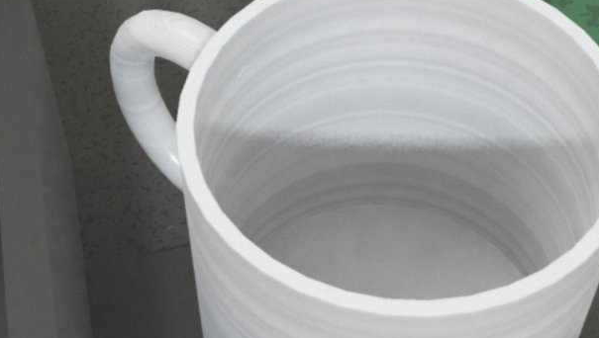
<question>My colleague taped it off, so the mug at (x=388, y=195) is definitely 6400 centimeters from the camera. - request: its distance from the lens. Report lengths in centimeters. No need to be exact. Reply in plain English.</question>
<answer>That 6400 centimeters doesn't fit this picture. I'd estimate 30 centimeters.</answer>
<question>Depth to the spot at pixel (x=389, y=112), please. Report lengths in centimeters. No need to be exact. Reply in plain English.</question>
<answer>Approximately 27 centimeters.</answer>
